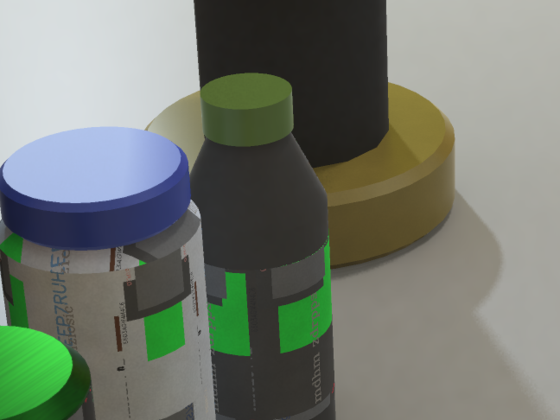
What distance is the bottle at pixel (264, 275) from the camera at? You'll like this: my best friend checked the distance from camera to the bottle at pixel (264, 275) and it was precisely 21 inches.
21 inches
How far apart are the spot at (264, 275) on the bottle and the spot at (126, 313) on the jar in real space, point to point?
3 inches
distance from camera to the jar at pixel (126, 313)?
18.3 inches
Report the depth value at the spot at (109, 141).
19.1 inches
